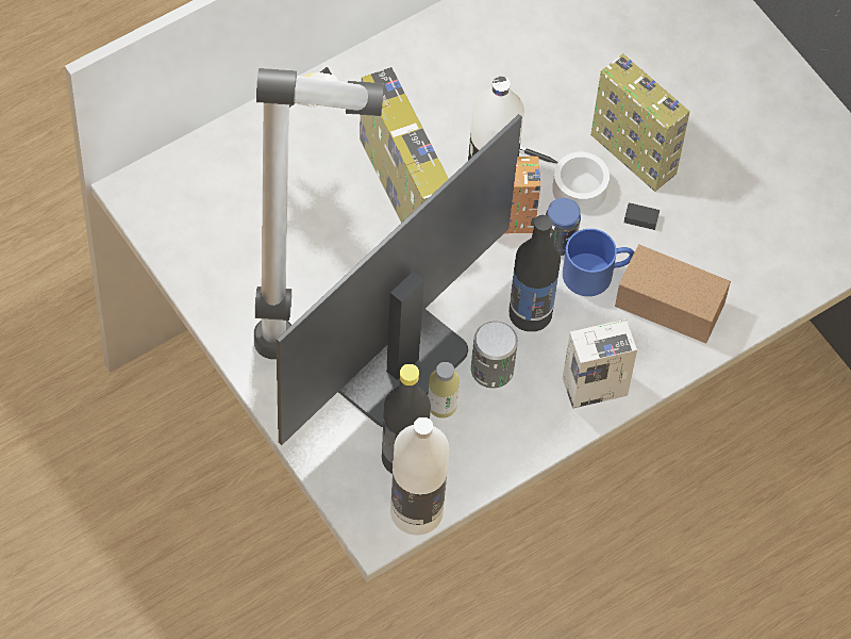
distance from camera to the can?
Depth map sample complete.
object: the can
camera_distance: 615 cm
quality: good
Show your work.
Distance ≈ 615.0 cm (from the question)
There's nothing to calculate: the depth is 615.0 cm.
